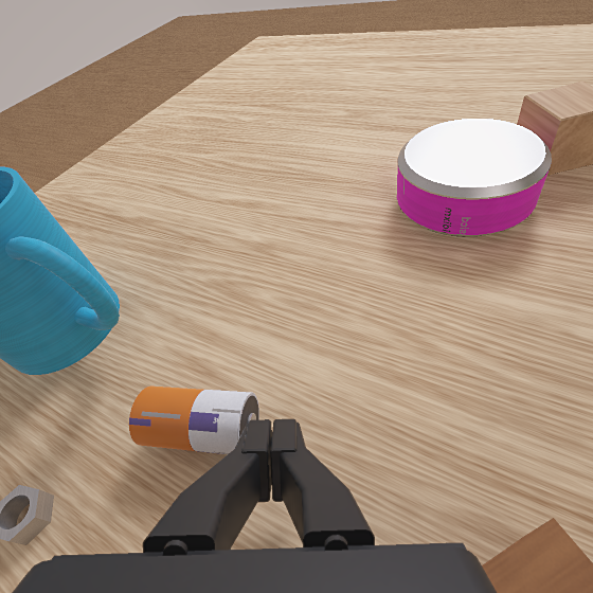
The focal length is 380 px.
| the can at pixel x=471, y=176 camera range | 20.9 cm |
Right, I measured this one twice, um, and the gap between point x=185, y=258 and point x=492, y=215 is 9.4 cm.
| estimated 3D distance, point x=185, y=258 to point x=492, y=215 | 9.4 cm |
